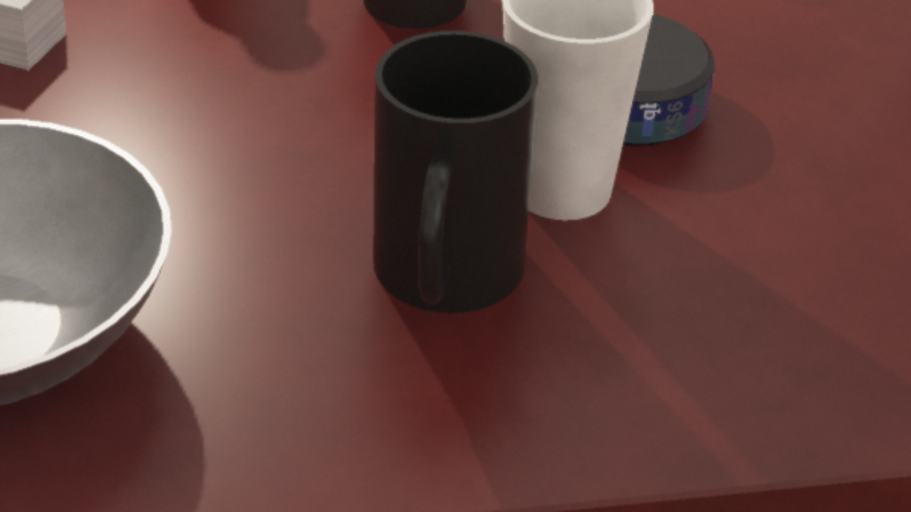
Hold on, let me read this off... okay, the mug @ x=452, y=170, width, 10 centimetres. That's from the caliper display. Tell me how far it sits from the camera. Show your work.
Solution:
Real size ≈ 10.0 cm (given)
Opposite edges: (375, 171), (531, 172)
Apparent size = √((531 - 375)² + (172 - 171)²) = 156 px
Focal length ≈ 1770 px
Distance = focal length × real size / apparent size = 1770 × 10.0 / 156 = 113.5 cm
